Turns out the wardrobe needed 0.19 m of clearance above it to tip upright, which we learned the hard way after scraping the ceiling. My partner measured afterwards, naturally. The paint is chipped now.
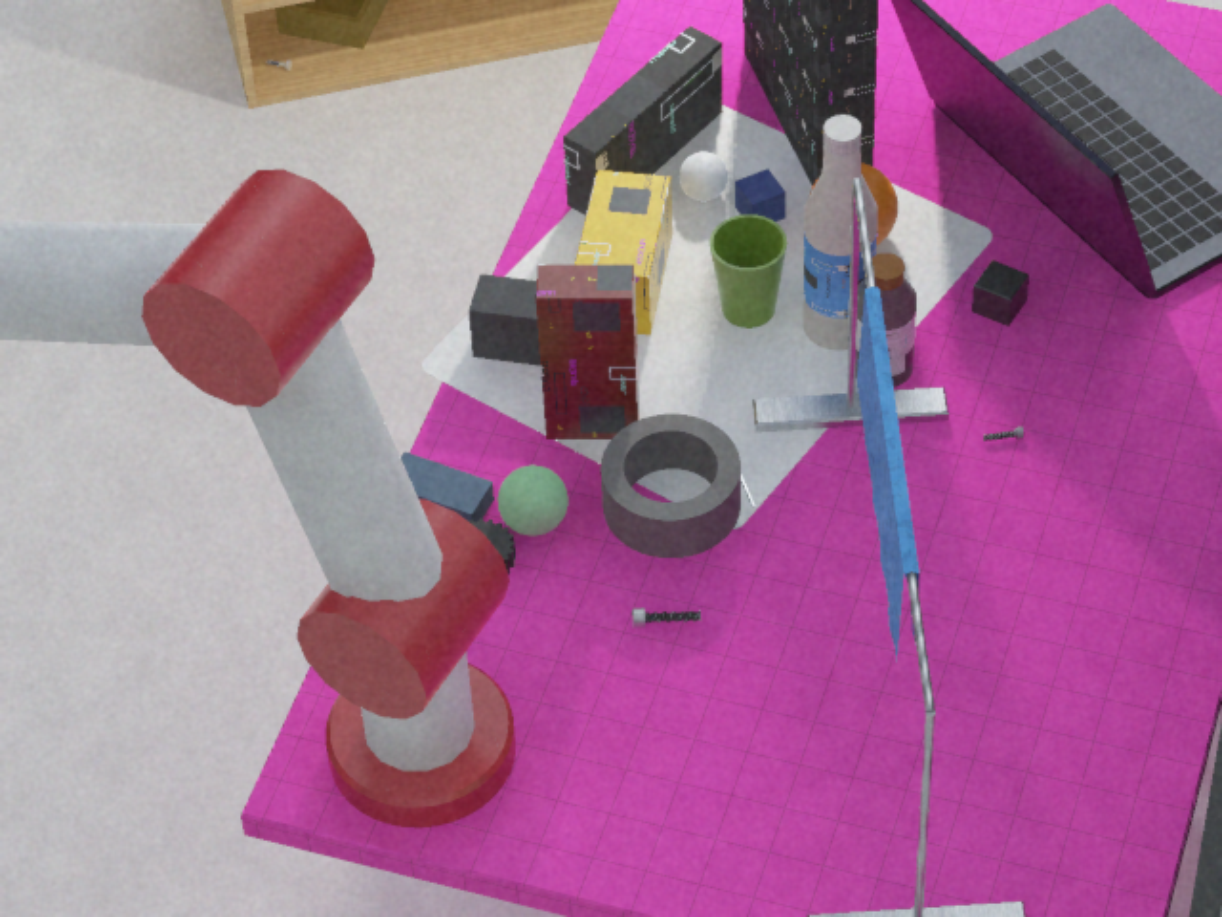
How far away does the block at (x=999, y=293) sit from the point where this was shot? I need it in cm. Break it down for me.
Physical size ≈ 4.6 cm
Edge pixels: (977, 284), (1025, 303)
Size in the image = √((1025 − 977)² + (303 − 284)²) = 52 px
Focal length ≈ 3460 px
Distance = focal length × physical size ÷ size in the image = 3460 × 4.6 ÷ 52 = 306.1 cm
